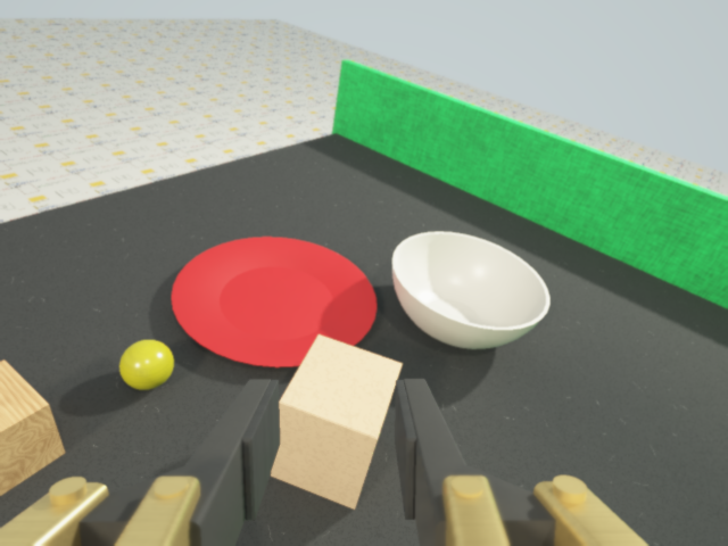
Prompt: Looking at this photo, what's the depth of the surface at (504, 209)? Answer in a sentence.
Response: The camera is 85.1 cm from the surface at (504, 209).

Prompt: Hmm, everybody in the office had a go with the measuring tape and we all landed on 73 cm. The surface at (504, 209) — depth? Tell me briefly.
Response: 73 cm.

